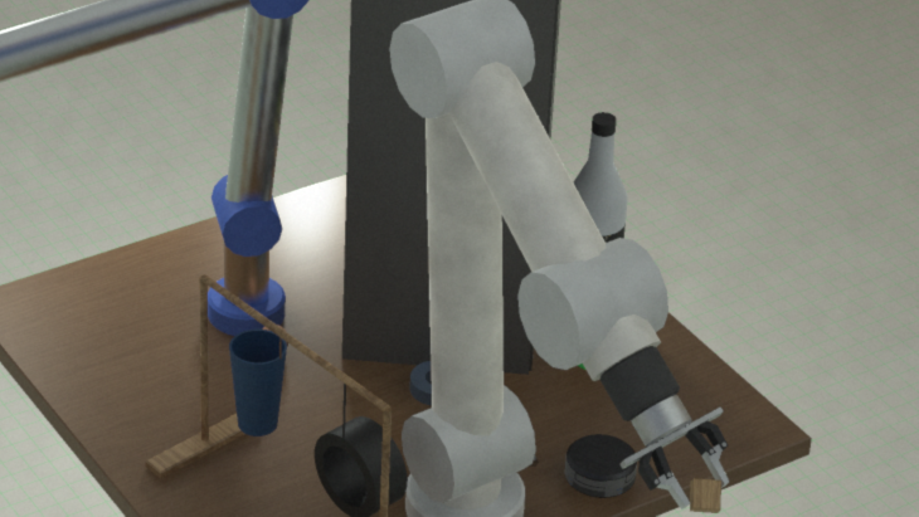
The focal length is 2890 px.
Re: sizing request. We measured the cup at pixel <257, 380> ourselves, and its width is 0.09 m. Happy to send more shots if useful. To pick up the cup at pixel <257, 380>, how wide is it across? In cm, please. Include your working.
True size ≈ 9.0 cm (from the question)
So the width is 9.0 cm.
